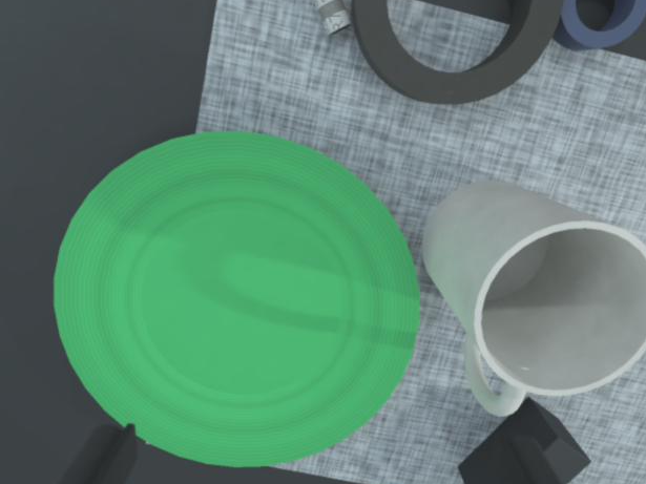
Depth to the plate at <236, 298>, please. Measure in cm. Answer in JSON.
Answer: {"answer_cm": 32}
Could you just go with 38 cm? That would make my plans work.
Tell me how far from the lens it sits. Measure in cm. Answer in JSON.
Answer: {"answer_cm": 32}
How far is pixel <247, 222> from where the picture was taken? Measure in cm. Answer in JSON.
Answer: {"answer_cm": 30.5}
